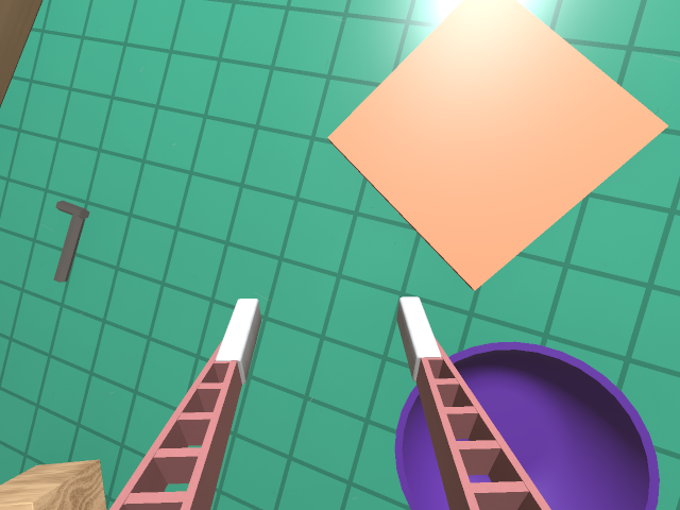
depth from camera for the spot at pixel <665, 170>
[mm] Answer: Roughly 139 millimeters.
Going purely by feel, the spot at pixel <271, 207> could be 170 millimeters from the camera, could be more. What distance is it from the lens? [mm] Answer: Roughly 176 millimeters.
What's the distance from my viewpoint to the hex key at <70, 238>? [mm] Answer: Roughly 196 millimeters.
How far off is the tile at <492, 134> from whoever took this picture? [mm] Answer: Roughly 147 millimeters.
